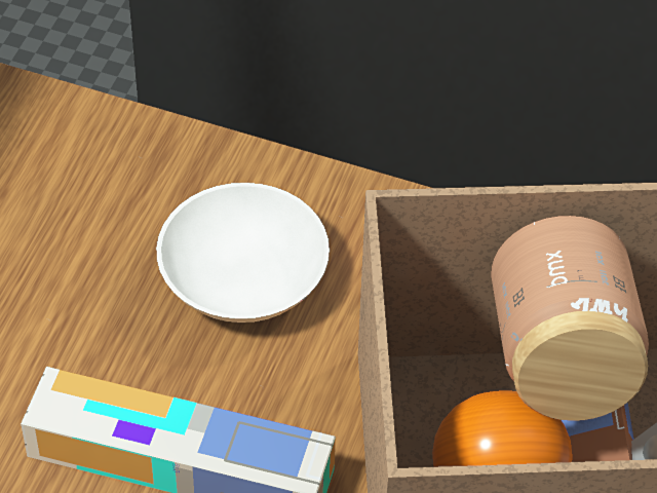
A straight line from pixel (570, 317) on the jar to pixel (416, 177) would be 826 mm long.
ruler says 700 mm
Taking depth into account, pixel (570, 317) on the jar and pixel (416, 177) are 700 mm apart.
